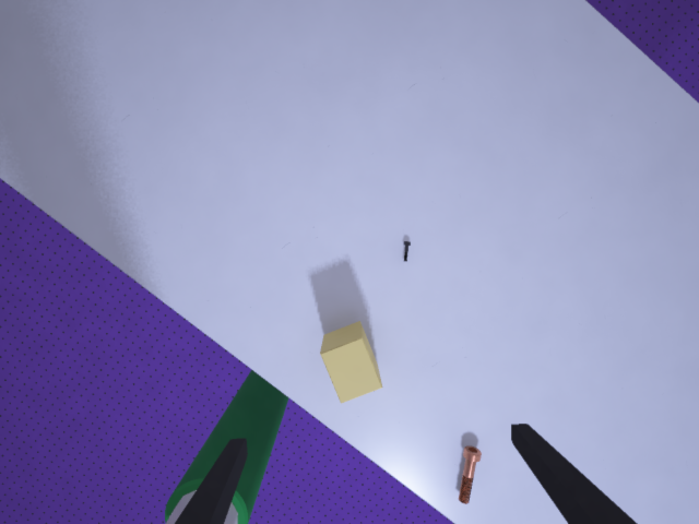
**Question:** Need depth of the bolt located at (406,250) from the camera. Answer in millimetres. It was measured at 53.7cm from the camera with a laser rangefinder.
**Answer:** 537 millimetres

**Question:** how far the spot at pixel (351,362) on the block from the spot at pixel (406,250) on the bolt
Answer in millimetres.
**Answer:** 168 millimetres

